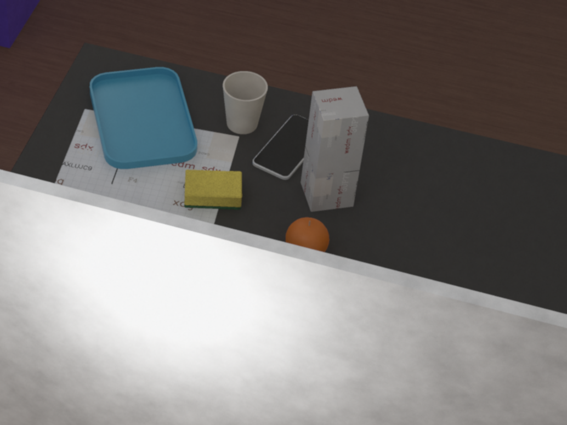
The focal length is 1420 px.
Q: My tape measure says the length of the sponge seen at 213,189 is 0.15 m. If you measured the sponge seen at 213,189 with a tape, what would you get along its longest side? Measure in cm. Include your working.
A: Real span ≈ 15.0 cm (from the question)
So the length is 15.0 cm.
